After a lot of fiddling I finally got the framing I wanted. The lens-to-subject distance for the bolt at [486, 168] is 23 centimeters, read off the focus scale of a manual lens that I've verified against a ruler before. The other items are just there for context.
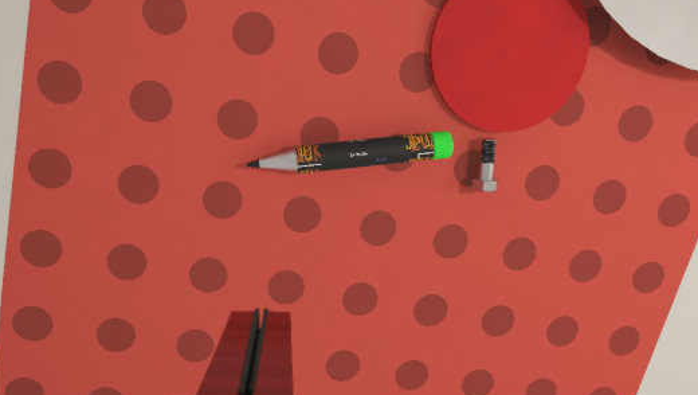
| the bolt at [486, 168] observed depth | 23 centimeters |
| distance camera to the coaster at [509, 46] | 22 centimeters |
